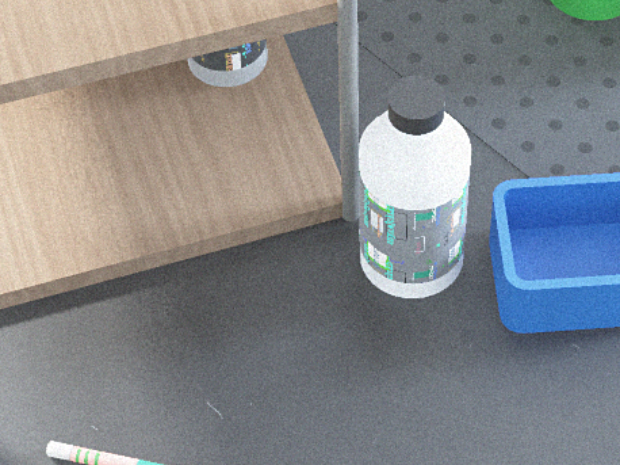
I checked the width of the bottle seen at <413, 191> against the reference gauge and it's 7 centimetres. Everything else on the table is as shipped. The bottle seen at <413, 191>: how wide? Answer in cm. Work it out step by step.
Physical size ≈ 7.0 cm (given)
There's nothing to calculate: the width is 7.0 cm.
